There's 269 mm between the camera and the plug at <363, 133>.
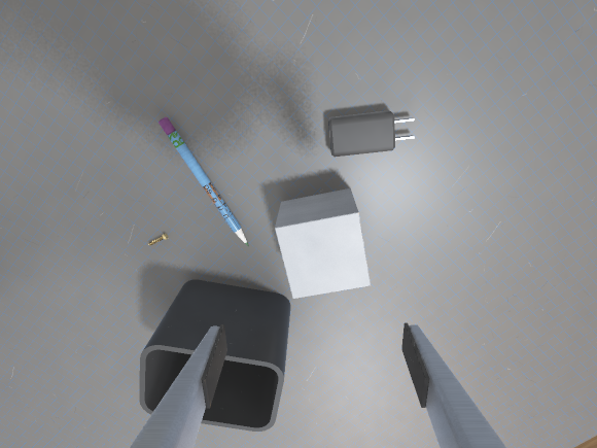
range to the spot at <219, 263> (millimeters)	334
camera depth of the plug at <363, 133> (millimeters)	269
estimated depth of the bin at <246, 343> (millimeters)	275
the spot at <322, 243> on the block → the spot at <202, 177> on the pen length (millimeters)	113
